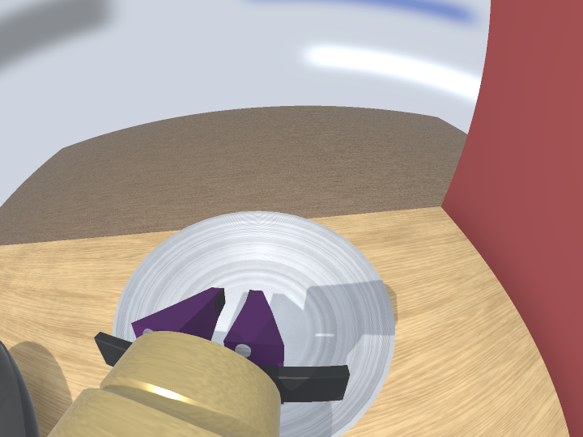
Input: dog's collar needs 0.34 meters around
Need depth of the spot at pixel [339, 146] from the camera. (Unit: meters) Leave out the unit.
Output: 2.529
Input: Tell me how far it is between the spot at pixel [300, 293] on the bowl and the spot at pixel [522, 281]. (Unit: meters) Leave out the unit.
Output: 0.239
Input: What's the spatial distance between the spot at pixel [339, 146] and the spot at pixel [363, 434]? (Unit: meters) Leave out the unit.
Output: 2.662
